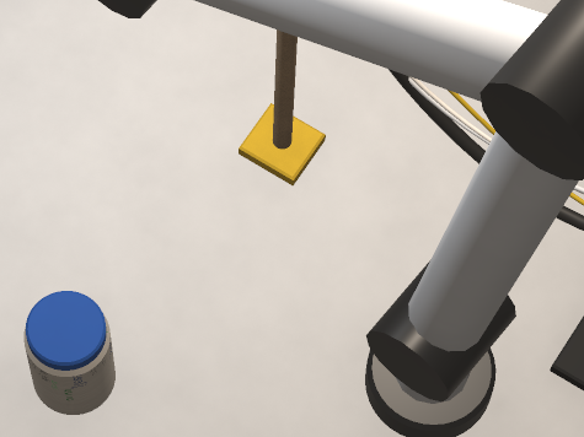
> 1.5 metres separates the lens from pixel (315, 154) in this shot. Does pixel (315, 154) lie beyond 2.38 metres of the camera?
nope
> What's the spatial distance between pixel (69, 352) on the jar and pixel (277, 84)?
0.2 metres
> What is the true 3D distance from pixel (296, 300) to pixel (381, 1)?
0.42 metres
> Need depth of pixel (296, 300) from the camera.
1.46 metres
